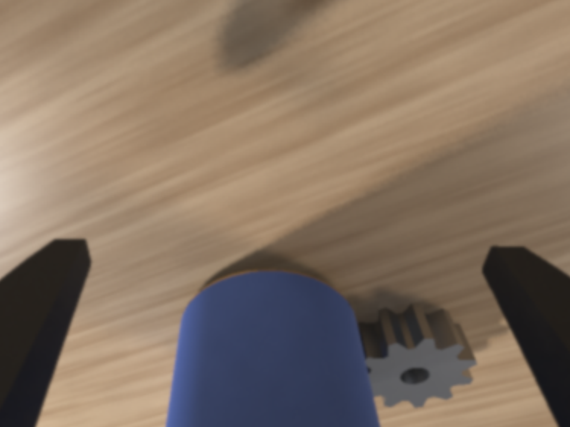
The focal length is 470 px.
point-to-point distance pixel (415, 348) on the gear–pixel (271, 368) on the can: 6.4cm
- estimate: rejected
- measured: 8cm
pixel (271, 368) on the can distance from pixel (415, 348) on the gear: 8cm
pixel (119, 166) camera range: 16.9cm
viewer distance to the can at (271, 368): 16.4cm
